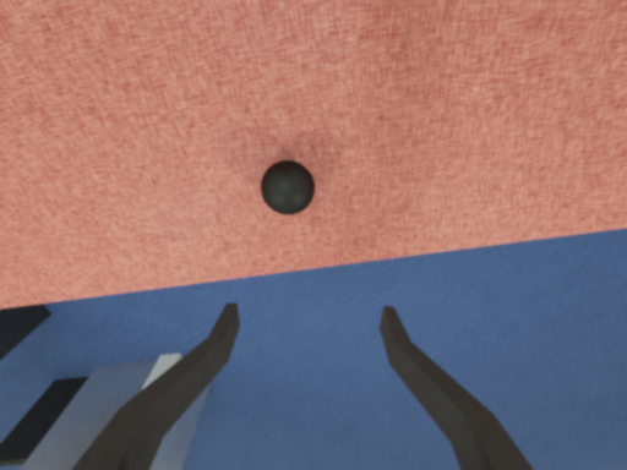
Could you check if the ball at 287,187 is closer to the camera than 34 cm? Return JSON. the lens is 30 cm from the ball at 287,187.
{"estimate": true}
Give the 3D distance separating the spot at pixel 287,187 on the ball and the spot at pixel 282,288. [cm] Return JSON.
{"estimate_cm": 103}
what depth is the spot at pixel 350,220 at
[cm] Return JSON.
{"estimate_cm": 39}
